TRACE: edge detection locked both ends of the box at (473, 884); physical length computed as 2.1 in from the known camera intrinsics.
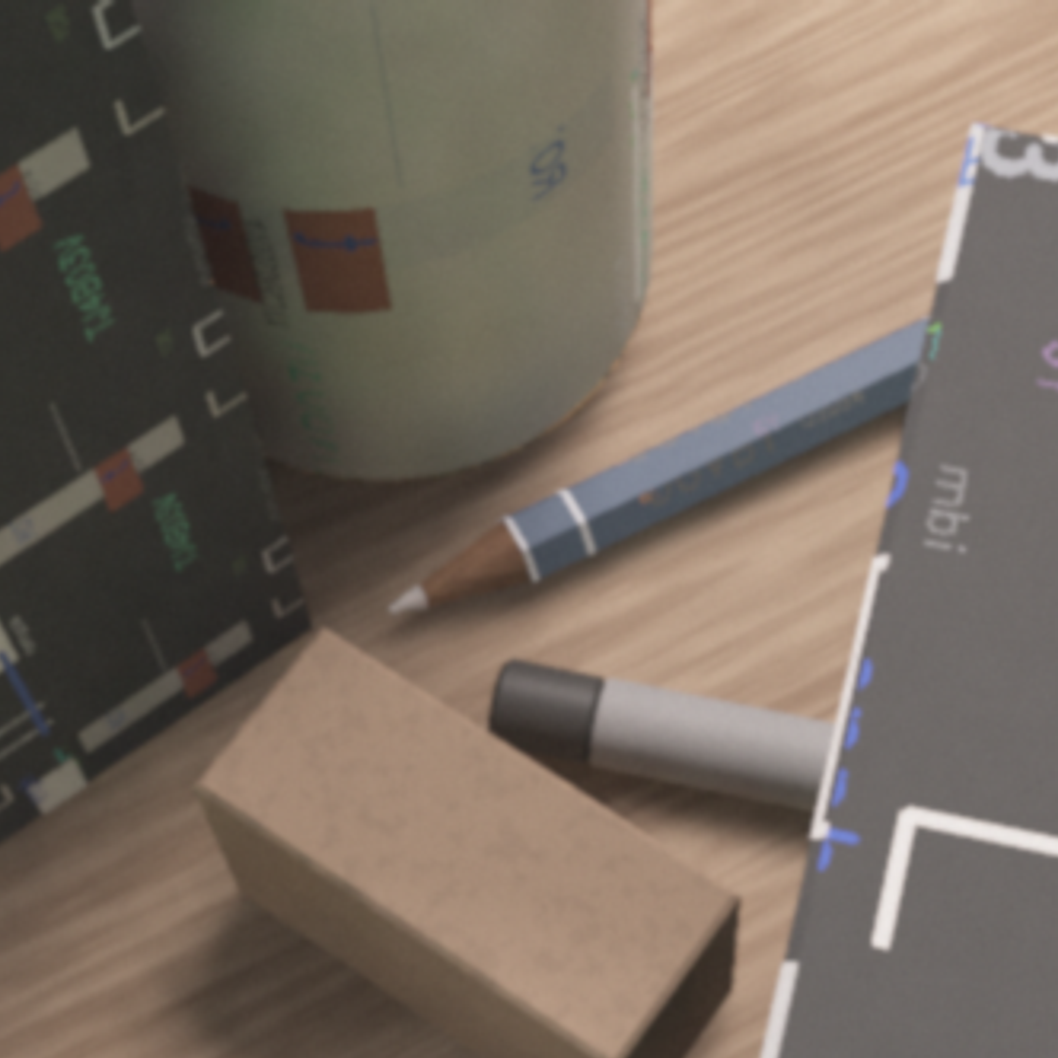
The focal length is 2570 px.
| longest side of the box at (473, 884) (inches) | 2.1 |
